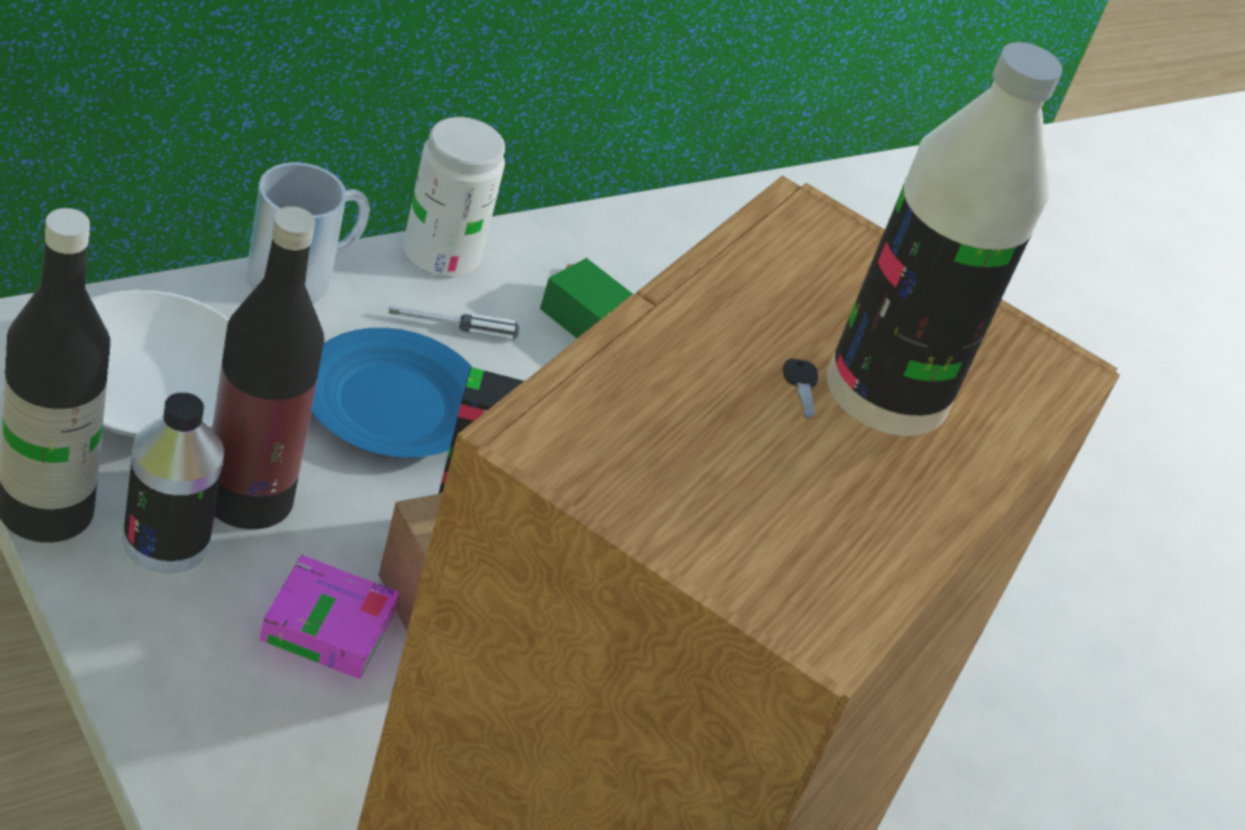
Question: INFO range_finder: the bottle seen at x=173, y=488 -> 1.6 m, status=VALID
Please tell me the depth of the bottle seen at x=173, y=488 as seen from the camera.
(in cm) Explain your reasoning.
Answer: Distance from the camera = 160.0 cm (your figure)
Answer: 160.0 cm
